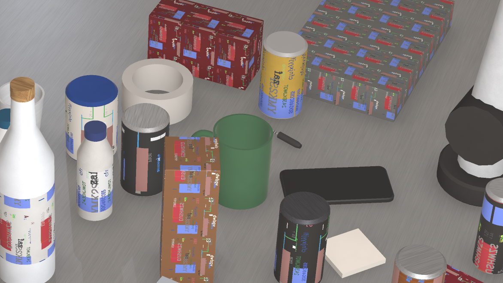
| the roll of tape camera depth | 258 cm |
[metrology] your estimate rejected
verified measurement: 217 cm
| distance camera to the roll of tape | 217 cm |
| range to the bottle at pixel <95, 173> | 192 cm |
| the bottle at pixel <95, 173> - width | 4 cm |
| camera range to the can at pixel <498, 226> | 190 cm |
